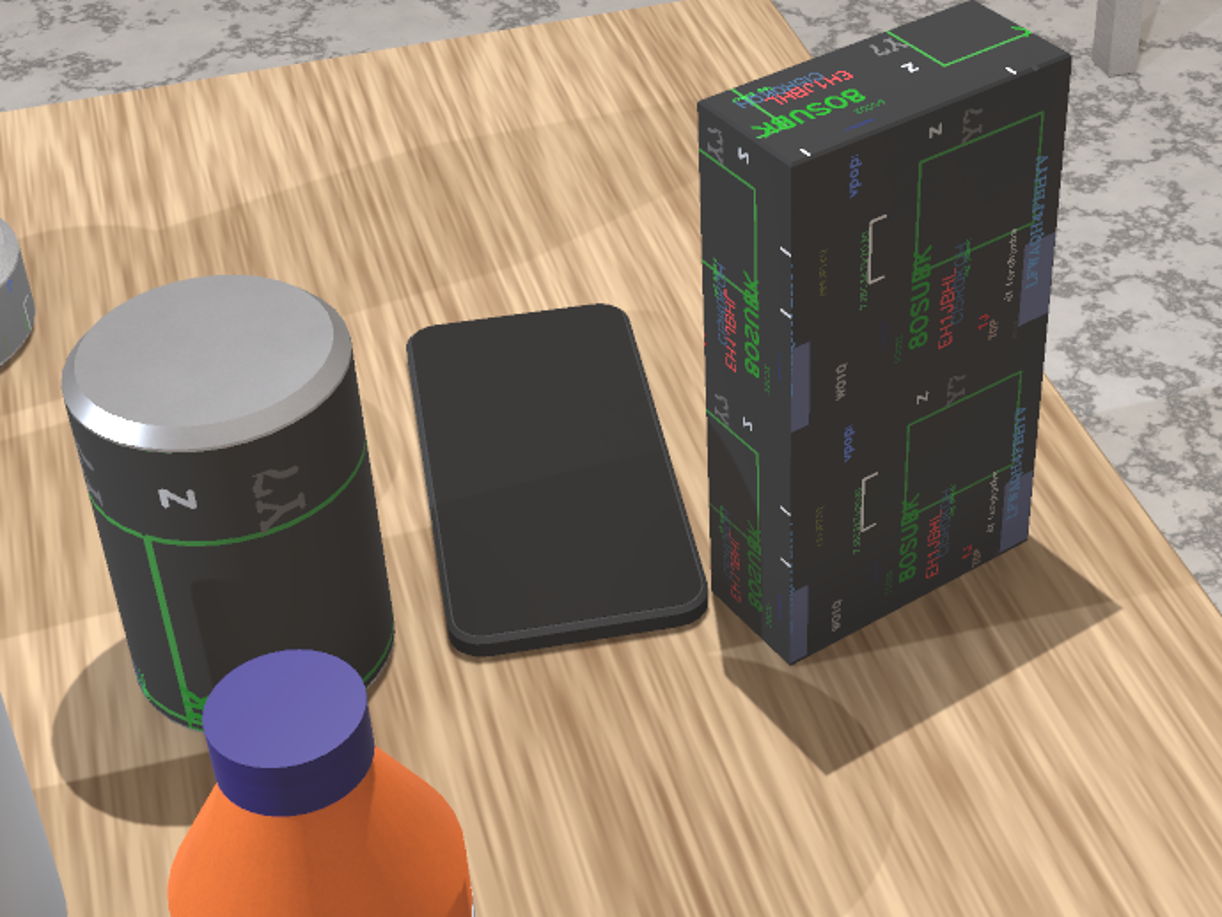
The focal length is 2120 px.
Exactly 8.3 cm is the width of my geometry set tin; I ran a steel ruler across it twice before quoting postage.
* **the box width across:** 10 cm
